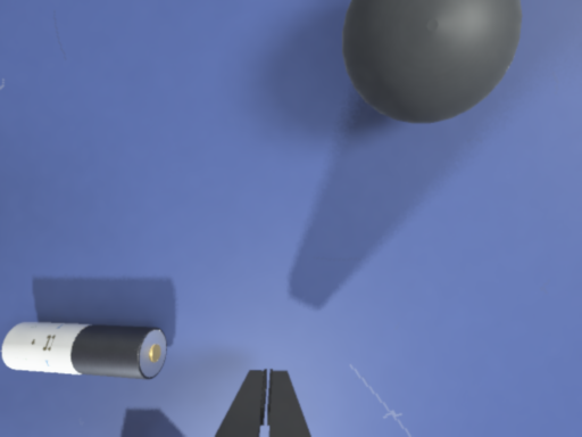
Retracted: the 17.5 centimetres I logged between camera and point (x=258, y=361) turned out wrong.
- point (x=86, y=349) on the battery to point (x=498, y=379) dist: 16.2 centimetres
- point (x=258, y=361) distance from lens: 17.4 centimetres
